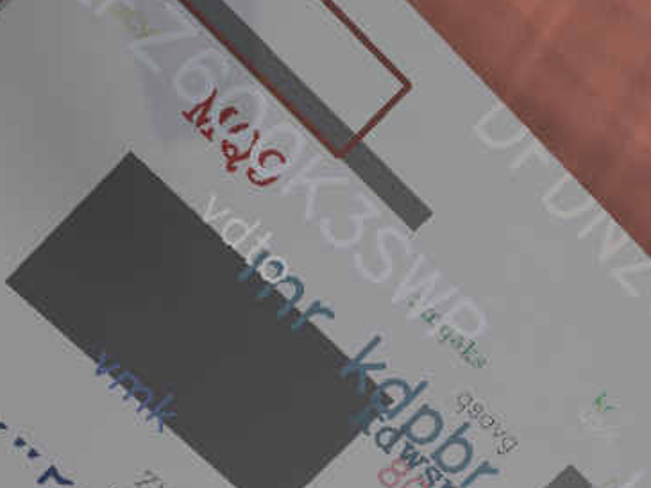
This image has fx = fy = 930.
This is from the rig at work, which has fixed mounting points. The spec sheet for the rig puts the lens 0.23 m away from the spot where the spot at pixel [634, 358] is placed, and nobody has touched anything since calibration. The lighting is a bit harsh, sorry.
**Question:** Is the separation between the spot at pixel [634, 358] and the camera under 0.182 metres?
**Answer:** No

